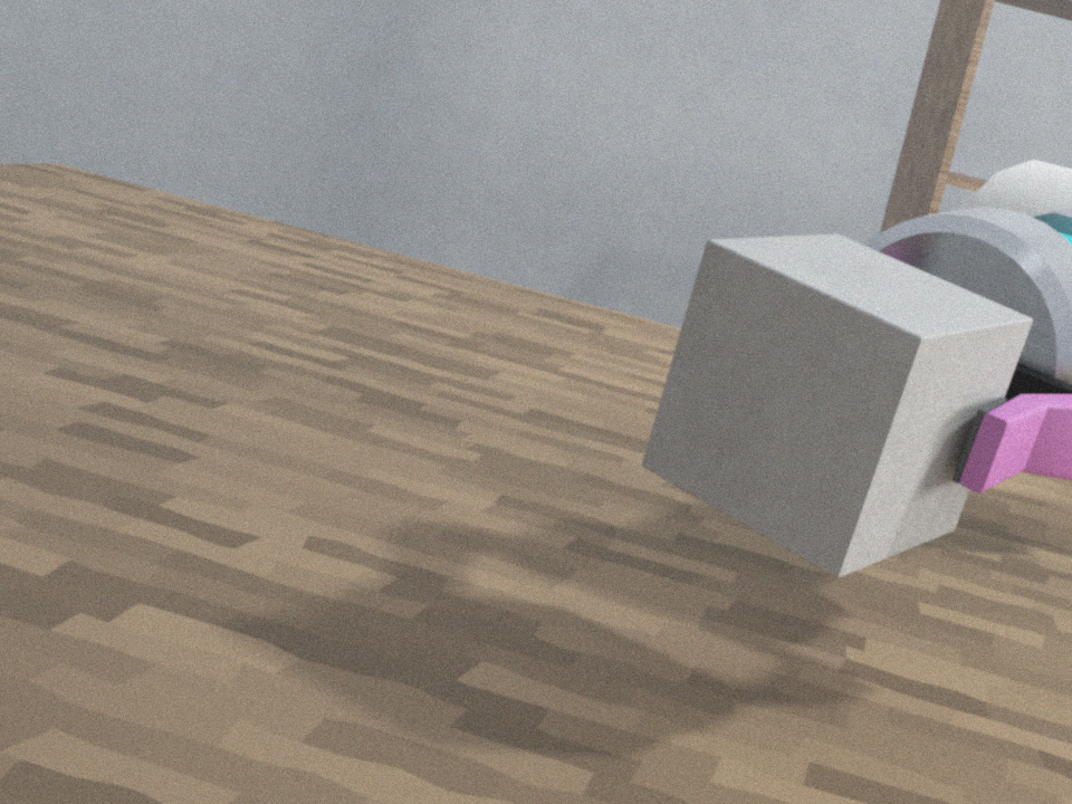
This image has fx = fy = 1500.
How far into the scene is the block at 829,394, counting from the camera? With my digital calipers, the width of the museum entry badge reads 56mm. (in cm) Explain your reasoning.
True span ≈ 7.1 cm
Edges: (677, 346), (961, 452)
Span in pixels = √((961 − 677)² + (452 − 346)²) = 303 px
Distance from the camera = focal length × true span ÷ span in pixels = 1500 × 7.1 ÷ 303 = 35.1 cm
